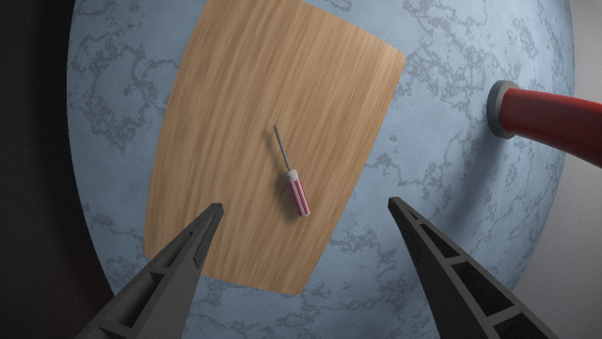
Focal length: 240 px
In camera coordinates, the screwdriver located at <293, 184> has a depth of 243 mm.
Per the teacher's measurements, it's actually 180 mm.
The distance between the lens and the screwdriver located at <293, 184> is 180 mm.
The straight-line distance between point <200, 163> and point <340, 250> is 146 mm.
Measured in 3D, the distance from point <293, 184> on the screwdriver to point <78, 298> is 472 mm.
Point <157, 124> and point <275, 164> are 95 mm apart.
